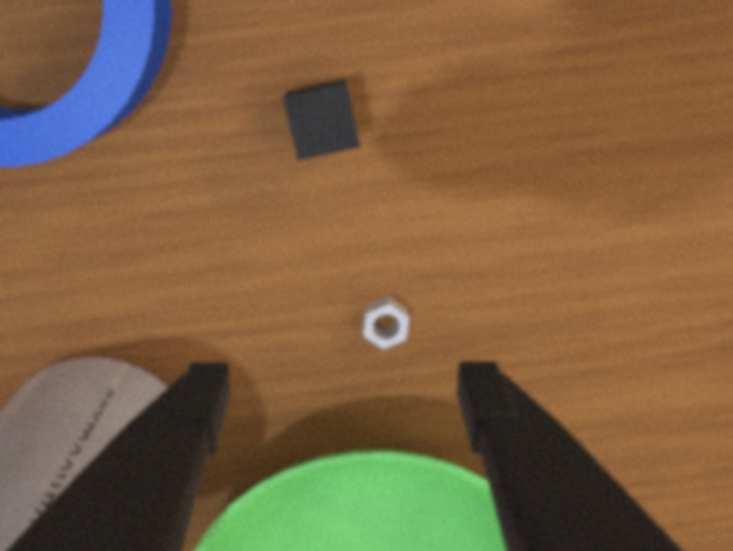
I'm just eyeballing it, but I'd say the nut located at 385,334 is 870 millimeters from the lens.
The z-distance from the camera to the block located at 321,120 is 214 millimeters.
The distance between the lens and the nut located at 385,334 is 263 millimeters.
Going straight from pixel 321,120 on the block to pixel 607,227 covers 118 millimeters.
